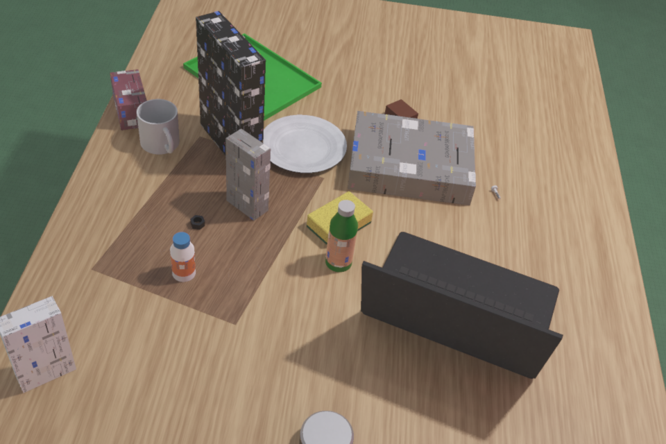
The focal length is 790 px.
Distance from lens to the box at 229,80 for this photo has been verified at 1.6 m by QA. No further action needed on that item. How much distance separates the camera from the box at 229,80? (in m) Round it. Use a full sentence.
The z-distance from the camera to the box at 229,80 is 1.6 m.
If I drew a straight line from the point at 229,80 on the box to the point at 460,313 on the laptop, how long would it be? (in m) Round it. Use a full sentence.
A straight line from the point at 229,80 on the box to the point at 460,313 on the laptop would be 0.7 m long.
